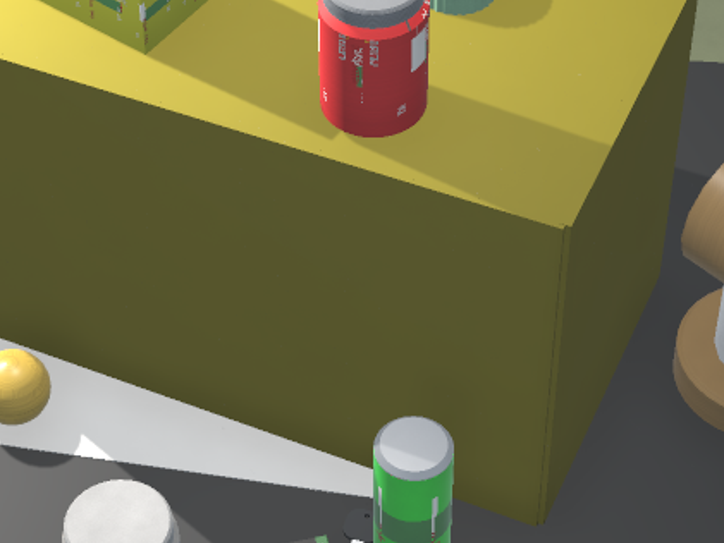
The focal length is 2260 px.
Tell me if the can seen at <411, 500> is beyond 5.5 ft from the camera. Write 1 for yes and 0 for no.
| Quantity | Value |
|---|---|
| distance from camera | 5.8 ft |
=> 1
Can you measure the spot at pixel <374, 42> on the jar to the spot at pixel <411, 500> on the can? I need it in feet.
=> 1.2
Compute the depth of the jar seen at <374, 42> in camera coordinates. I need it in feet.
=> 5.3
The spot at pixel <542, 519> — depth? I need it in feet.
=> 6.2
